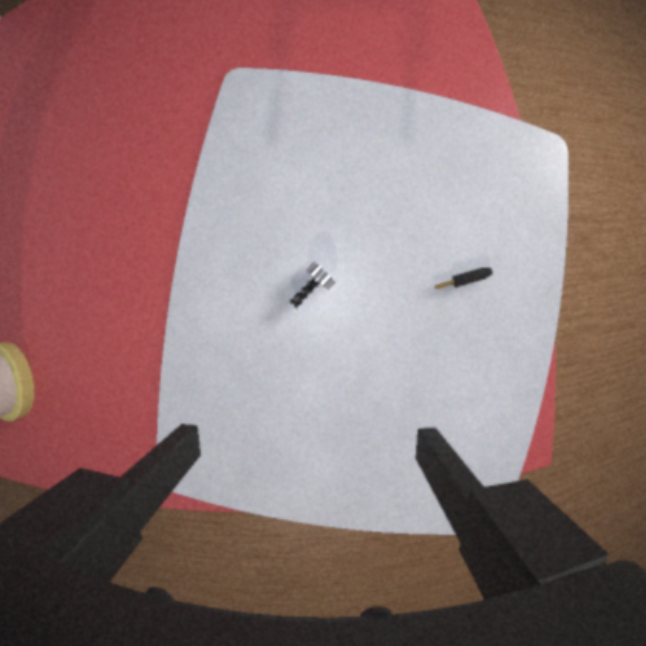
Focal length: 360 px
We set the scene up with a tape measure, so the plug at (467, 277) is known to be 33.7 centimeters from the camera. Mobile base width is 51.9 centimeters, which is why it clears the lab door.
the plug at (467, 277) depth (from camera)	33.7 centimeters
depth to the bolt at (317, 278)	32.5 centimeters
